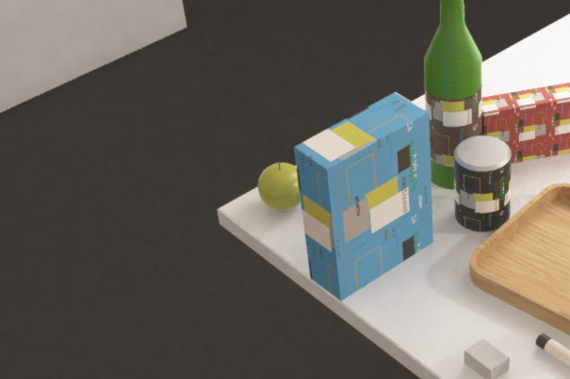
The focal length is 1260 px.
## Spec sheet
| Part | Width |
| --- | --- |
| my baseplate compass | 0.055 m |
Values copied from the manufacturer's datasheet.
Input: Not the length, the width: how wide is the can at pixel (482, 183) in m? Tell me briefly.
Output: In reality, the can at pixel (482, 183) is 0.07 m wide.
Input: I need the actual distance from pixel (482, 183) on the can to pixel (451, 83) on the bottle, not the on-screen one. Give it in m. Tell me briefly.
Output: Straight-line distance, pixel (482, 183) on the can to pixel (451, 83) on the bottle: 0.14 m.
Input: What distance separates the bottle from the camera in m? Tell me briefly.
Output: The distance from the camera to the bottle is 1.62 m.
